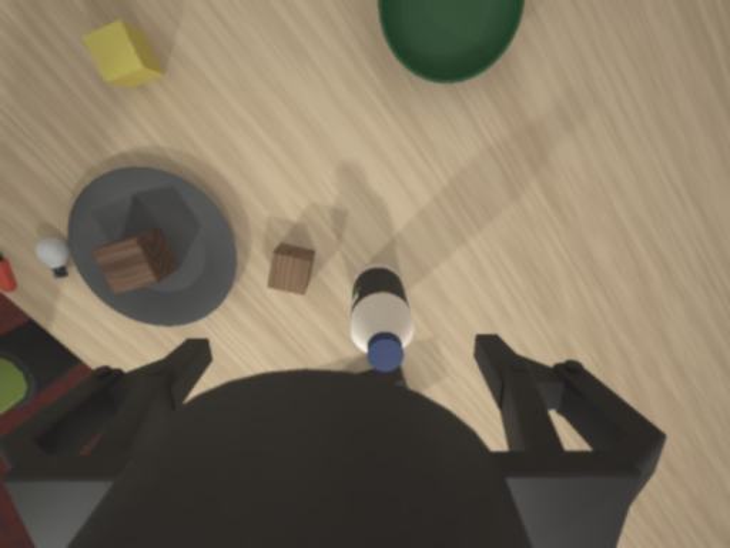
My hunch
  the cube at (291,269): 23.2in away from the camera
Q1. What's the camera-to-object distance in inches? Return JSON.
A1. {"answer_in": 15.4}

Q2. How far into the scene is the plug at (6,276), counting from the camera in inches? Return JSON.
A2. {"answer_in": 16.6}

